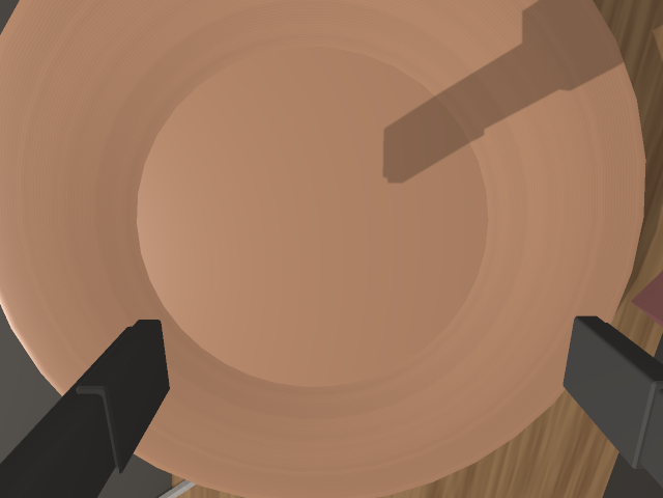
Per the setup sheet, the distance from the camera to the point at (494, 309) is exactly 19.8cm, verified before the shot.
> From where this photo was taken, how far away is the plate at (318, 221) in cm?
18.8
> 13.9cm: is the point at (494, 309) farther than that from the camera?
Yes.
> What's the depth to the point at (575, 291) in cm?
18.7
